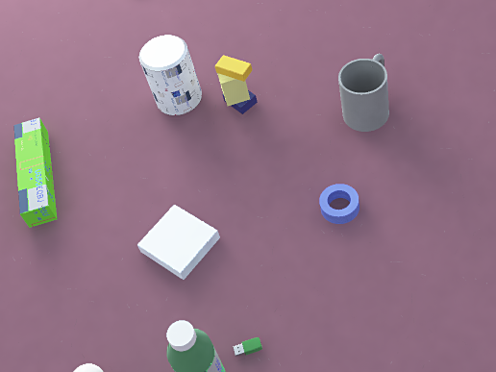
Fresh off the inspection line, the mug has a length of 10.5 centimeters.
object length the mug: 10.5 centimeters
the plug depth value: 99.8 centimeters
